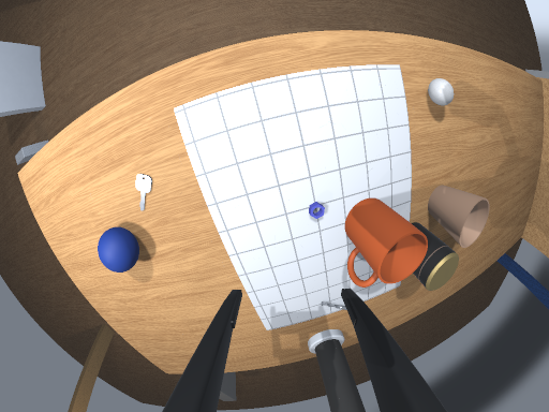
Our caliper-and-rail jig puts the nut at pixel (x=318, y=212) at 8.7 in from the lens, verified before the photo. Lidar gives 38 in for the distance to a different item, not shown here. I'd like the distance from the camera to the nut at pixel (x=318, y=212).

8.7 in

